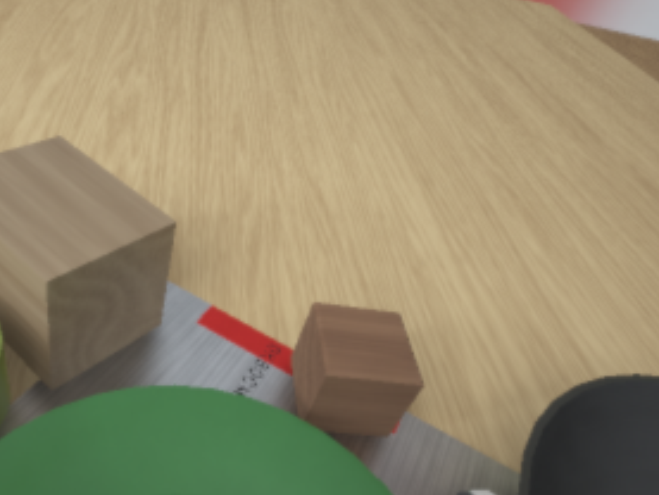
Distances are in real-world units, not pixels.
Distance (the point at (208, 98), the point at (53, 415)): 31 cm
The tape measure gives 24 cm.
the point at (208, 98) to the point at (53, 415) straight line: 24 cm
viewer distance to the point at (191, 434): 14 cm
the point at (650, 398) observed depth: 18 cm
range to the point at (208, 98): 33 cm
